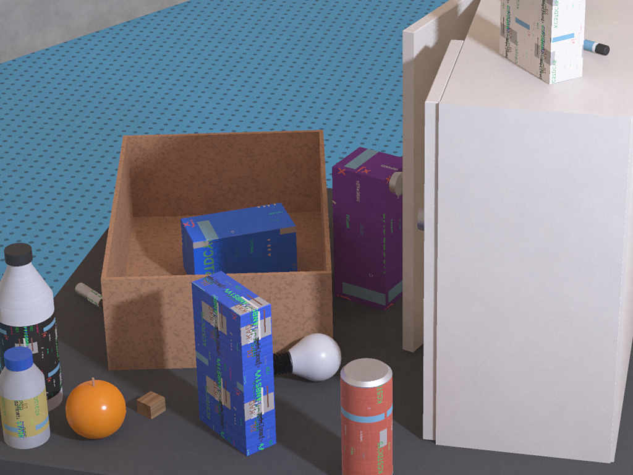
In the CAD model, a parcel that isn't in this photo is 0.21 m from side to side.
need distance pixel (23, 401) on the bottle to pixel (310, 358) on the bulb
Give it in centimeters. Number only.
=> 33
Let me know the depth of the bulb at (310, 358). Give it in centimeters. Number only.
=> 217
